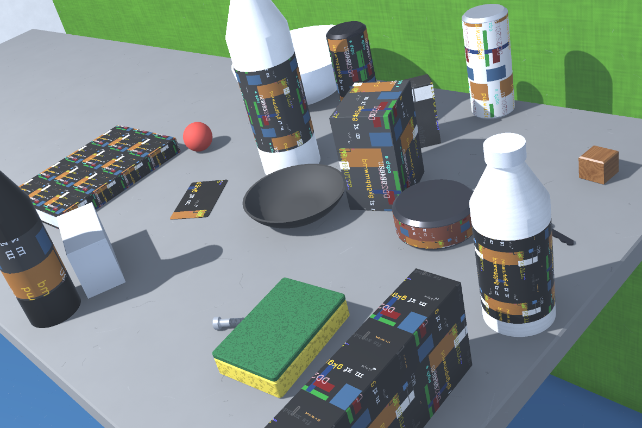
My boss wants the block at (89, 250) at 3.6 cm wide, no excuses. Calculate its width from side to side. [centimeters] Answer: 4.8 cm
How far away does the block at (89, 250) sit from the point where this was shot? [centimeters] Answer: 77.6 cm
